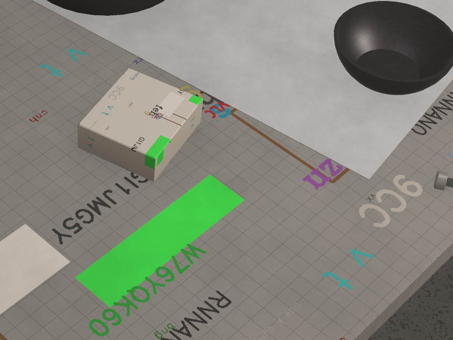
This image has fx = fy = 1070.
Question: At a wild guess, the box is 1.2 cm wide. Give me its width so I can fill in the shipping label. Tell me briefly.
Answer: Maybe 8 cm.

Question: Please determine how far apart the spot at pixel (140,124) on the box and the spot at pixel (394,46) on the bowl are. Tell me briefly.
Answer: Roughly 27 cm.

